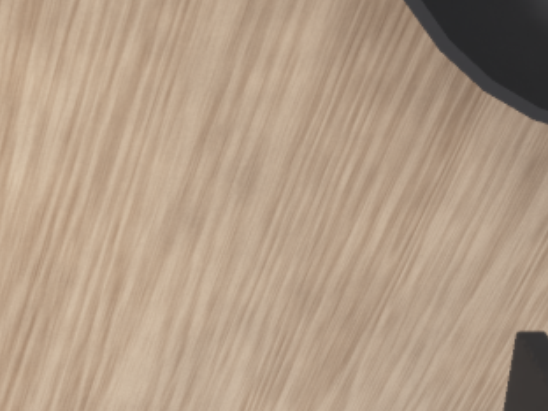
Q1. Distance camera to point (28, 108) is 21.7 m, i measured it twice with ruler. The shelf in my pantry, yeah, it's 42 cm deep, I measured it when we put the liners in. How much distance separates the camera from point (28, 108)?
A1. It looks closer to 21.7 cm, so I'd double-check that 21.7 m.

